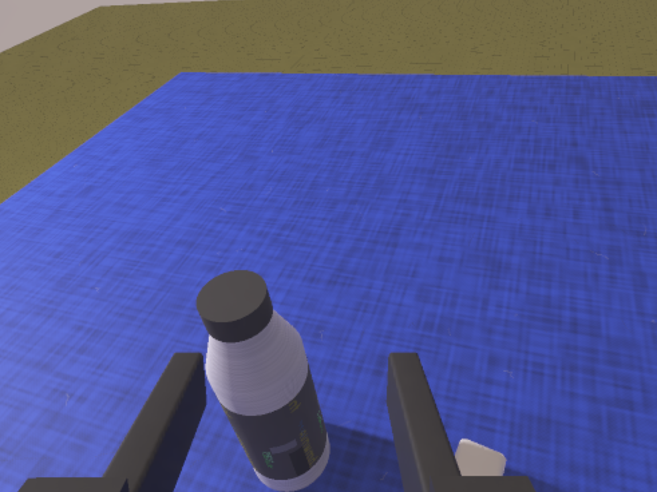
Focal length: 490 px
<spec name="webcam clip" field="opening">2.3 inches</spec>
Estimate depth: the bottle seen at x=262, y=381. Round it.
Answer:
Roughly 8 inches.
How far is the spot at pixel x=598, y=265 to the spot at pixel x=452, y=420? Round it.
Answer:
Roughly 7 inches.
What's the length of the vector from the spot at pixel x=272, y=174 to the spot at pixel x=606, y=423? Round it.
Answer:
Roughly 15 inches.
